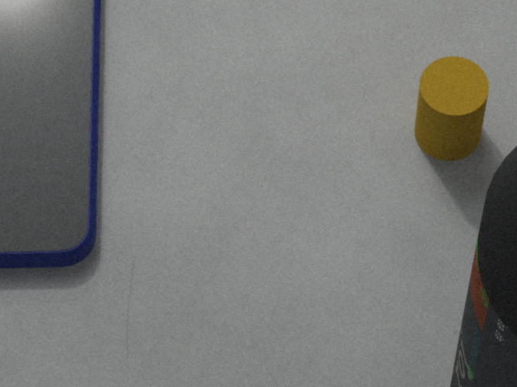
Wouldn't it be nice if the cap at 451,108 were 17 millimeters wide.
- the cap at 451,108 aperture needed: 20 millimeters
